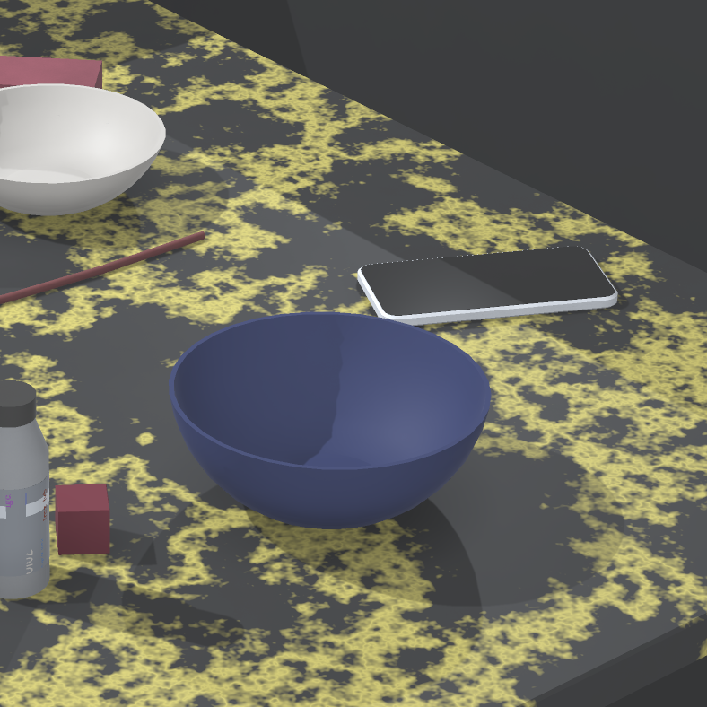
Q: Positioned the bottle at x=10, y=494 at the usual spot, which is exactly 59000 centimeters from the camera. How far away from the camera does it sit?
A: 59000 centimeters can't be right. It looks like about 191 centimeters.
